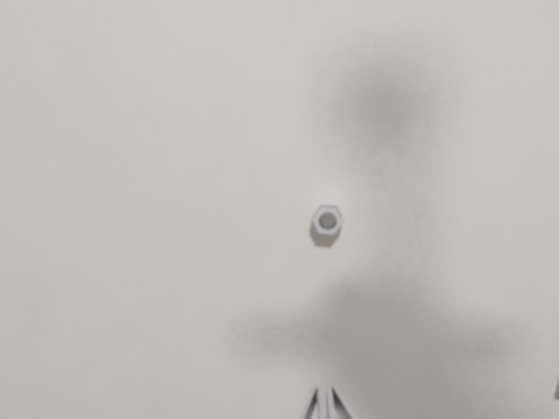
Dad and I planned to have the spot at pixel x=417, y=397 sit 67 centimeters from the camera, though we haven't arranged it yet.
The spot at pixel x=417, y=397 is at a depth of 27 centimeters.
